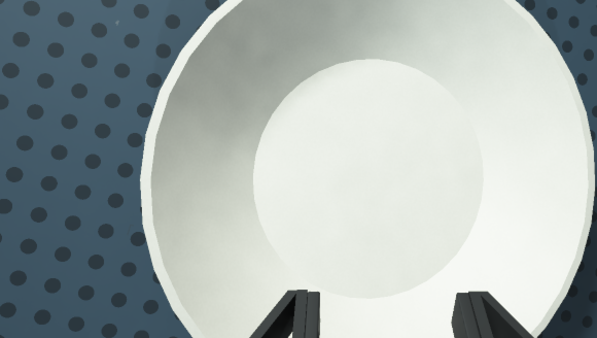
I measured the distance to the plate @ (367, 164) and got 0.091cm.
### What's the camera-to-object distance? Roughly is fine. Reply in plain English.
Roughly 20cm. The 0.091cm figure must have the wrong number or unit.

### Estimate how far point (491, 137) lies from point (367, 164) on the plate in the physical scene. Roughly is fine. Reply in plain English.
Close to 5cm.

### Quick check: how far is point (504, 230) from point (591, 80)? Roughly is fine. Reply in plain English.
About 8cm.

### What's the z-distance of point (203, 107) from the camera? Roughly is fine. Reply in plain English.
I'd estimate 17cm.

